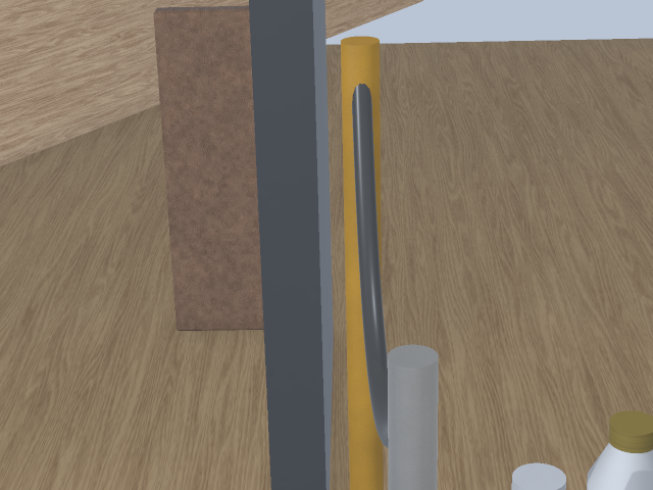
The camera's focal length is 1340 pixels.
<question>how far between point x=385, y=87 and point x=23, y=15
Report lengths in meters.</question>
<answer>1.287</answer>
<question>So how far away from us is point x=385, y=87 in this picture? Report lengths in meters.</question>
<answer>4.559</answer>
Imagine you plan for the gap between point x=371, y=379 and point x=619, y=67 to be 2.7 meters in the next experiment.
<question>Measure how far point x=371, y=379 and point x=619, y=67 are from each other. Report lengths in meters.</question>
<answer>4.3</answer>
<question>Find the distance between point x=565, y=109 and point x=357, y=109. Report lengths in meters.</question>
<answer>3.716</answer>
